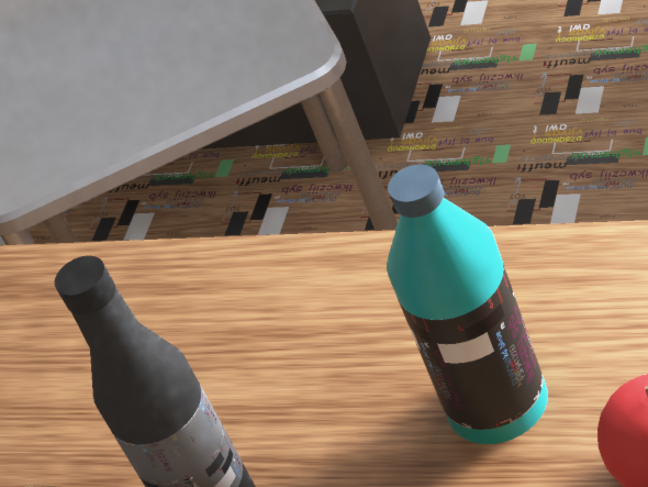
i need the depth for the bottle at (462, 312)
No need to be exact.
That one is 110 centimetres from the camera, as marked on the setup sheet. 110 centimetres
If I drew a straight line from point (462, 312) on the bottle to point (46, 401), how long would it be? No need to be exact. about 36 centimetres
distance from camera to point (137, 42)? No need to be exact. about 217 centimetres
